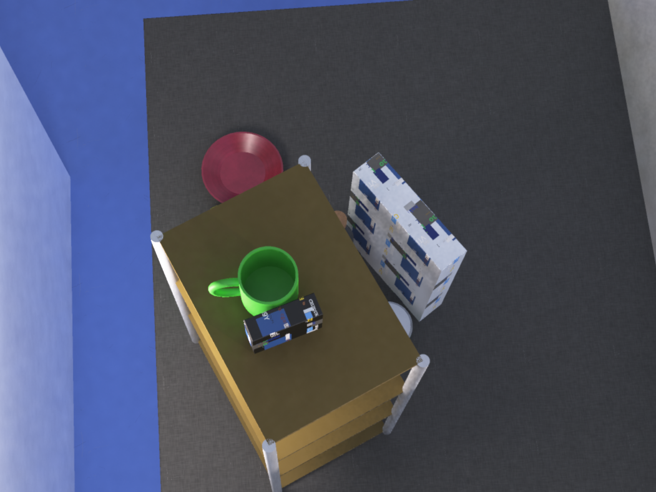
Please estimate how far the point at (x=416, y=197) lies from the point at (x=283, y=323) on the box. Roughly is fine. Roughly 0.5 metres.
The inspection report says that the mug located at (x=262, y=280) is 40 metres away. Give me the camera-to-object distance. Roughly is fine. It looks closer to 1.4 metres, so I'd double-check that 40 metres.
